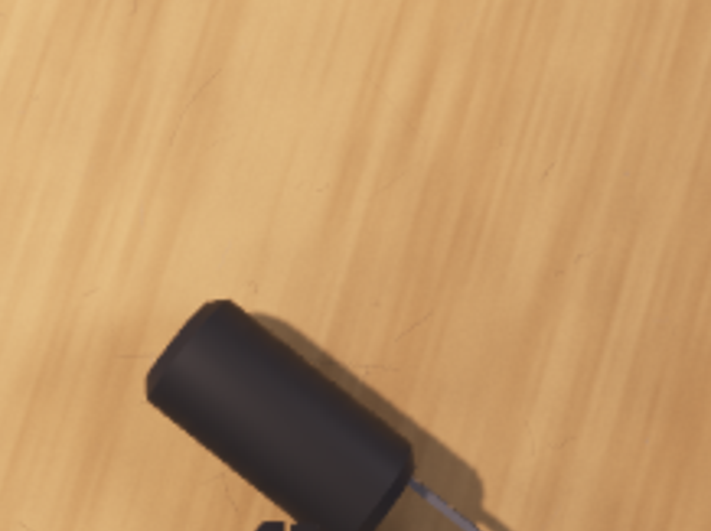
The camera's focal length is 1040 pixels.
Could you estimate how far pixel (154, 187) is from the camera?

20.8 cm

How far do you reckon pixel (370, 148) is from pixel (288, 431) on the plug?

6.1 cm

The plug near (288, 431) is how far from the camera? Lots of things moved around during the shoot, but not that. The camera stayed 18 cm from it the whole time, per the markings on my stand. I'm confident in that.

18 cm

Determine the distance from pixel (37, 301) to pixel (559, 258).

10.4 cm

